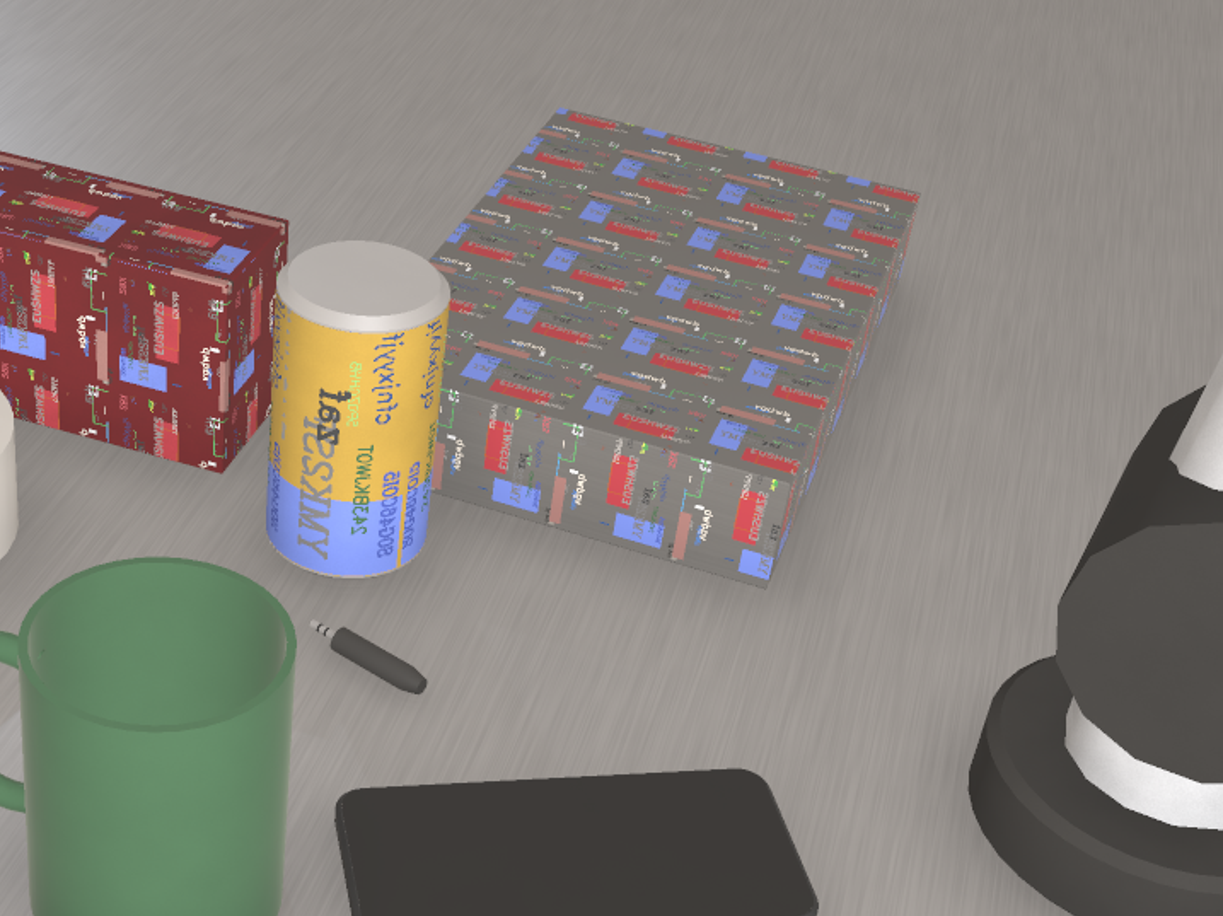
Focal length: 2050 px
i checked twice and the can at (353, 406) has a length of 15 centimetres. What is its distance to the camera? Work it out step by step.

Physical size = 15.0 cm, as given
Edges: (350, 579), (365, 240)
Apparent size = sqrt((365 - 350)**2 + (579 - 240)**2) = 339 px
Distance from the camera = focal length * physical size / apparent size = 2050 * 15.0 / 339 = 90.7 cm
